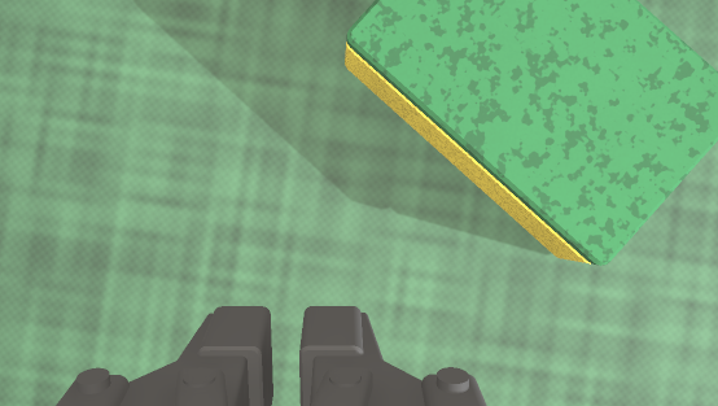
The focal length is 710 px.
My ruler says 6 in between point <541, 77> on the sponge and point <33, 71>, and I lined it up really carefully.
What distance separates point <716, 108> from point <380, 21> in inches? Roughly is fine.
around 4 in
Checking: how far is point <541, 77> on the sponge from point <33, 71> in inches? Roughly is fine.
6 in
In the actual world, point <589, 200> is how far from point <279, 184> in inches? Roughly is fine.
around 4 in
